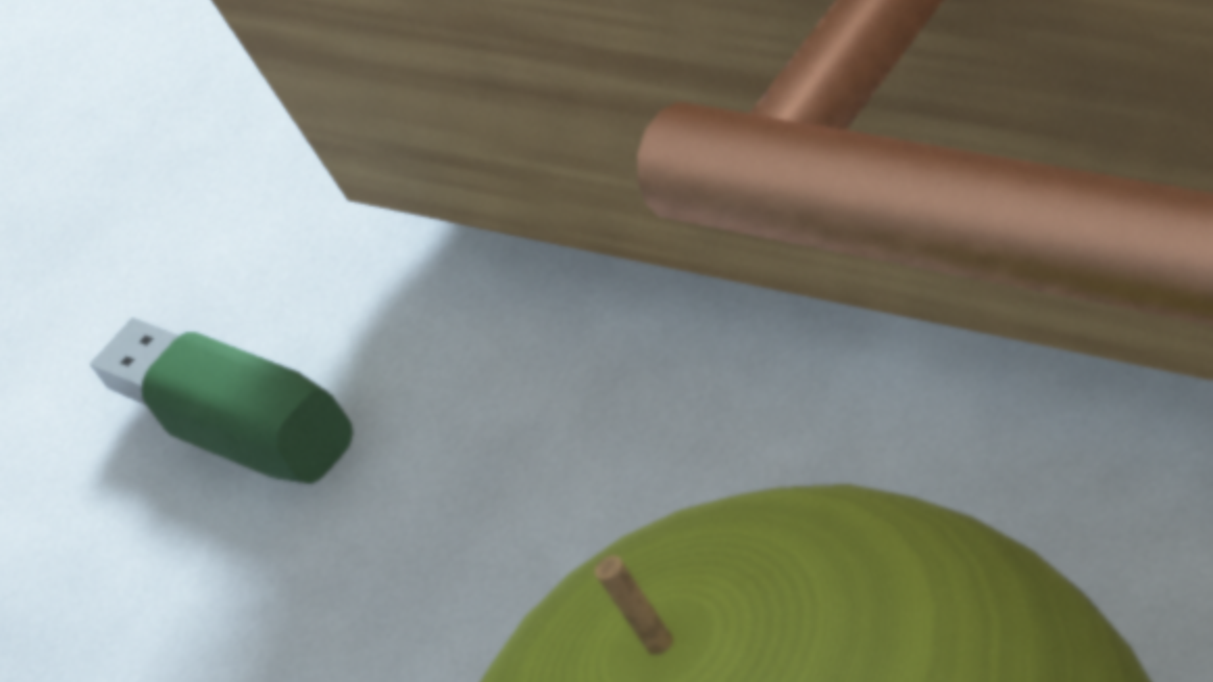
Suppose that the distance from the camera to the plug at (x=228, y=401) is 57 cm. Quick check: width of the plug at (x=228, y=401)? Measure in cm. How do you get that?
Depth ≈ 57.0 cm (your figure)
Opposite edges: (202, 446), (242, 350)
Size in pixels = sqrt((242 - 202)^2 + (446 - 350)^2) = 104 px
Focal length ≈ 4730 px
True size = depth * size in pixels / focal length = 57.0 * 104 / 4730 = 1.3 cm
